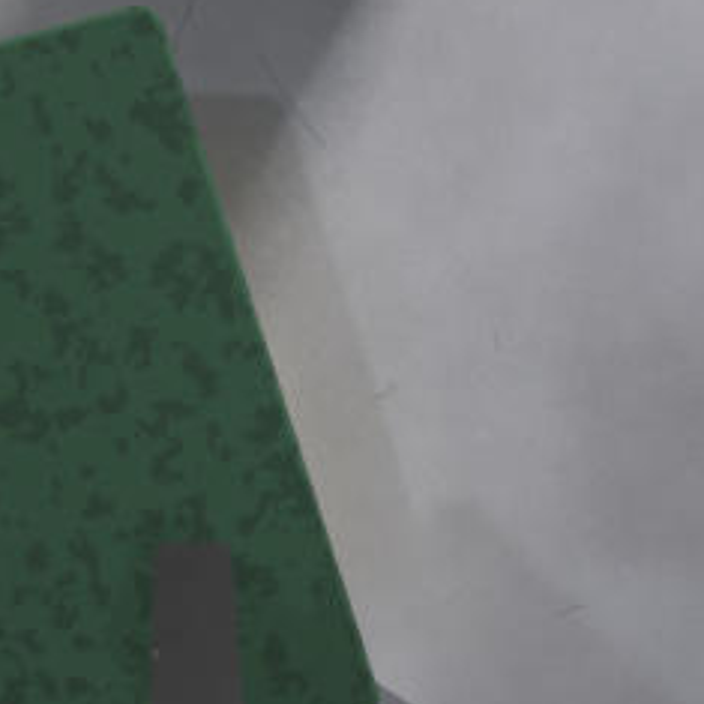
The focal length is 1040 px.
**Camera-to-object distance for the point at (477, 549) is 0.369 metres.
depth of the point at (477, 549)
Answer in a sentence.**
The point at (477, 549) is at a depth of 0.369 metres.

